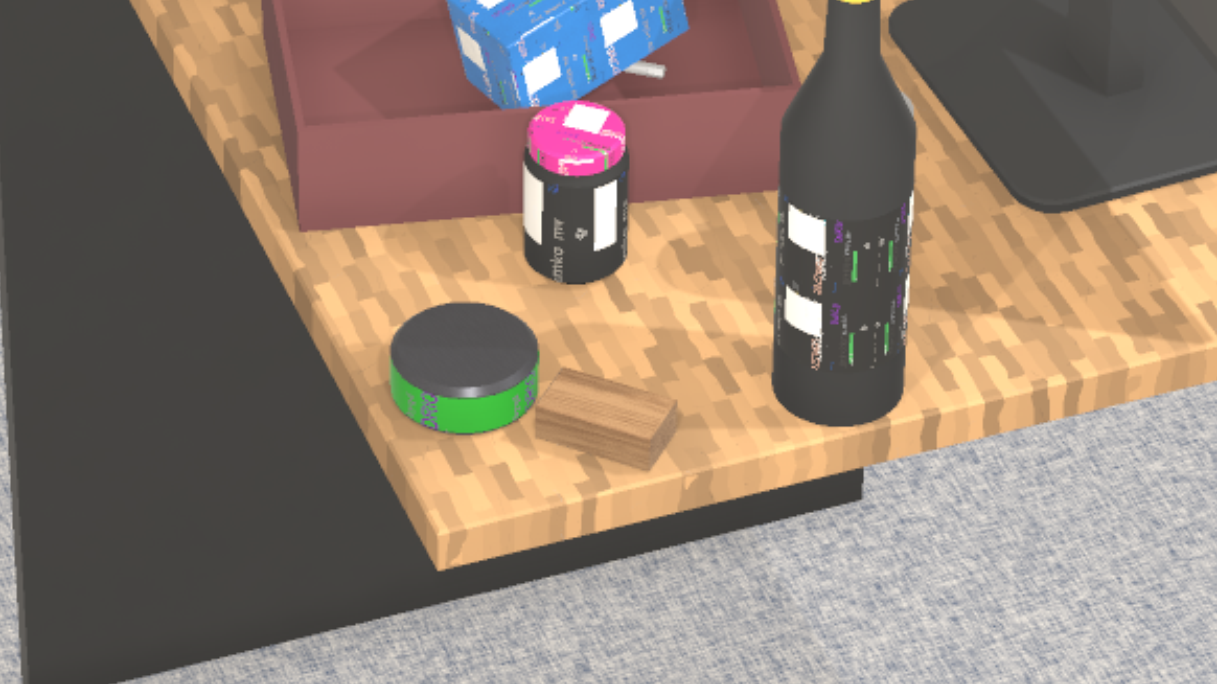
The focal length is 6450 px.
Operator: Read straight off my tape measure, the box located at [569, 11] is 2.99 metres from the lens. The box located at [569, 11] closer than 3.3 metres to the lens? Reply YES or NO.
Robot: YES.
